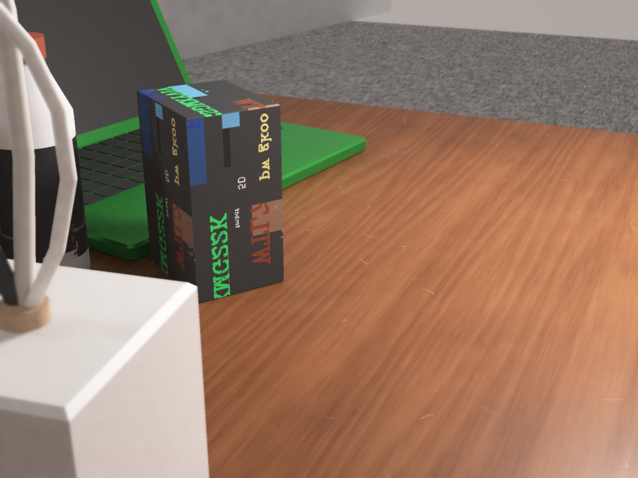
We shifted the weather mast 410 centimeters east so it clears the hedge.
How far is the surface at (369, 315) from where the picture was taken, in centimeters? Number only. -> 52.6
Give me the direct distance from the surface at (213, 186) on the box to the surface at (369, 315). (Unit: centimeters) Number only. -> 11.8
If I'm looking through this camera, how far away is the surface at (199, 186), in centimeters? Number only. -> 51.2
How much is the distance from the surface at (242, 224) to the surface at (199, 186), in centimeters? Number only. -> 3.9
